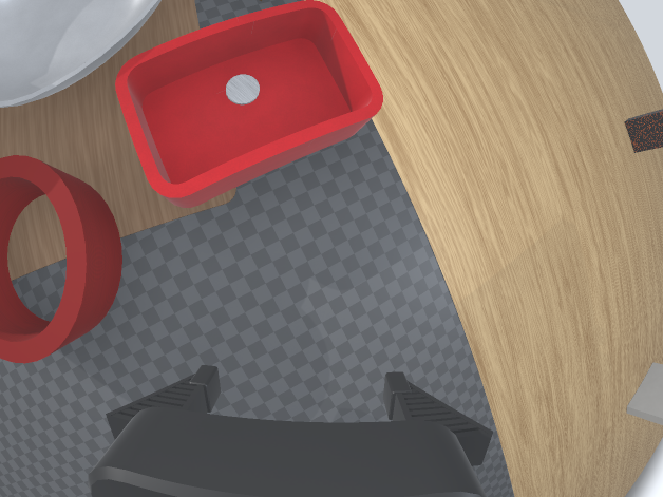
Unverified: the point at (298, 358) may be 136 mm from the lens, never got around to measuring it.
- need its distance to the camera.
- 187 mm
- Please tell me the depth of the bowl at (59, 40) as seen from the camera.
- 136 mm
